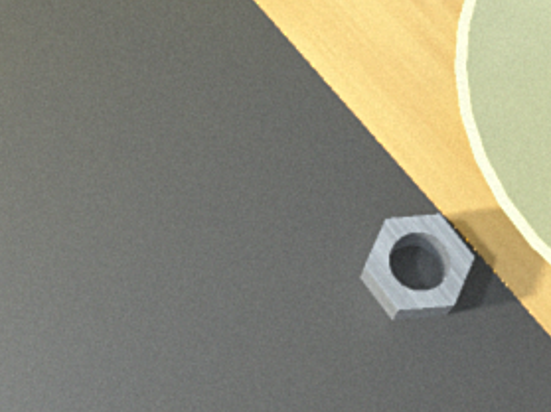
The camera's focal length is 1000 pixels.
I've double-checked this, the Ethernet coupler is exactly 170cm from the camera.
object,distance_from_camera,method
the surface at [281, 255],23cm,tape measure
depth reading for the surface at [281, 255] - 23cm
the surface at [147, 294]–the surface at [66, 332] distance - 2cm
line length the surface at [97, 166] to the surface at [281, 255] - 4.9cm
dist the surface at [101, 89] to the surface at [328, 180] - 6cm
